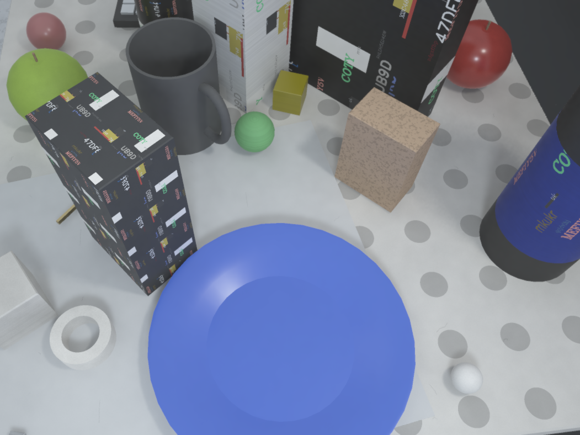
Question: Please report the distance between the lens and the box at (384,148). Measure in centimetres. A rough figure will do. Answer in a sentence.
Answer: The box at (384,148) sits about 47 centimetres away.

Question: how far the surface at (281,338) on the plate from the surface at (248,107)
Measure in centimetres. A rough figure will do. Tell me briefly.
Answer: About 27 centimetres.

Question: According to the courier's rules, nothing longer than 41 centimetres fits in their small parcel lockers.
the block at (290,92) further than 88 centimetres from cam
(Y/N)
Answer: N

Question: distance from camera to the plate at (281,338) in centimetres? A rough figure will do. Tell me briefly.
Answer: Roughly 46 centimetres from the viewpoint.

